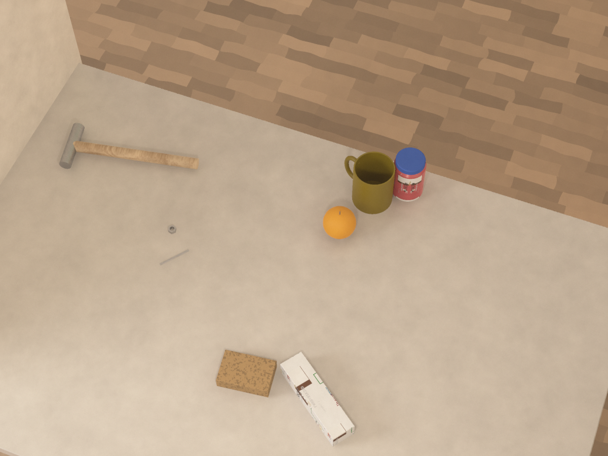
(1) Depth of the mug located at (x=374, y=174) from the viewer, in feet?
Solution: Approximately 8.2 ft
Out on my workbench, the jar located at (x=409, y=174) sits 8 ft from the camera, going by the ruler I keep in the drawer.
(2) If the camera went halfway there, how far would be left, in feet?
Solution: 4 ft
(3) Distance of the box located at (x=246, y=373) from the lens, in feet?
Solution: Approximately 7.5 ft
